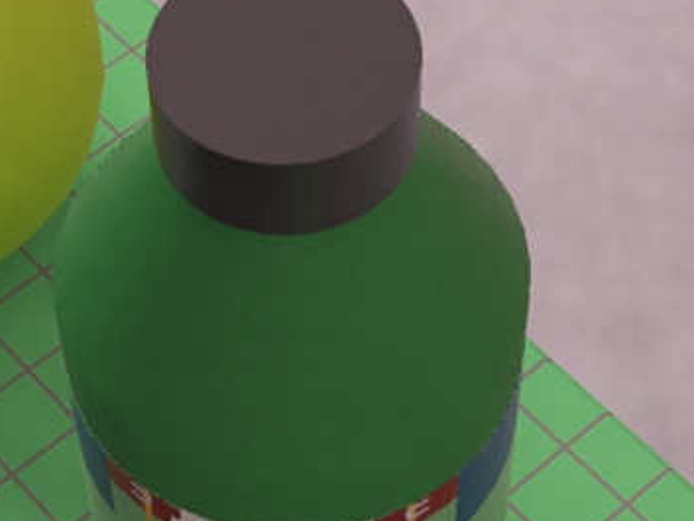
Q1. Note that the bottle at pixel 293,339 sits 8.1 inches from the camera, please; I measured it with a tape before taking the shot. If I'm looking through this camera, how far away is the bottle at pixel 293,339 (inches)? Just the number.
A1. 8.1

